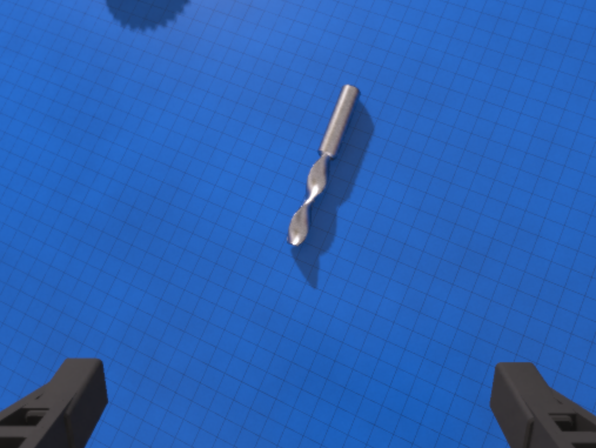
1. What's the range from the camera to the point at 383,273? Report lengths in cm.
approximately 24 cm
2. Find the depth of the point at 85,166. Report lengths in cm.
approximately 27 cm
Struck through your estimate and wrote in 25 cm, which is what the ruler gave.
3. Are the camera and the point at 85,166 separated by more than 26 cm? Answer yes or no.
no
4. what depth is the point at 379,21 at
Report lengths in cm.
approximately 24 cm
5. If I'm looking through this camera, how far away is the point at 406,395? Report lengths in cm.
approximately 21 cm
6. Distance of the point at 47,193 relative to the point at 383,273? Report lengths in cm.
approximately 16 cm
